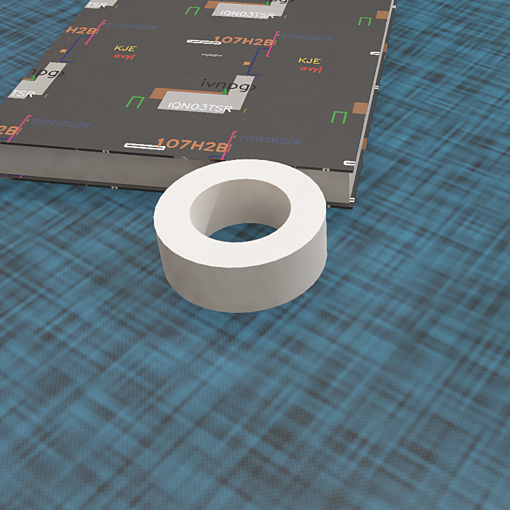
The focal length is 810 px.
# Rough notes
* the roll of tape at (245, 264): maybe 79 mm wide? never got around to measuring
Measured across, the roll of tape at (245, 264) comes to 52 mm.
